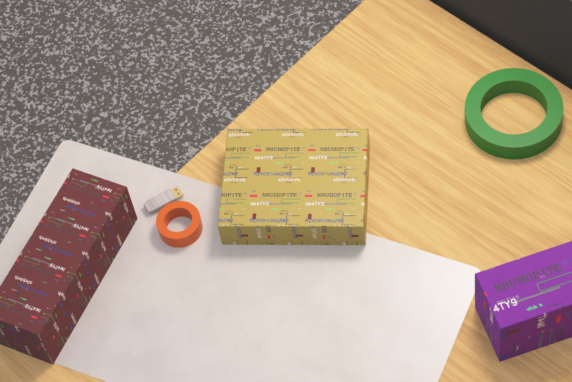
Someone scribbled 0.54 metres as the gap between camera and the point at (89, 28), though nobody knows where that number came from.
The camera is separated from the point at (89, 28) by 2.89 metres.
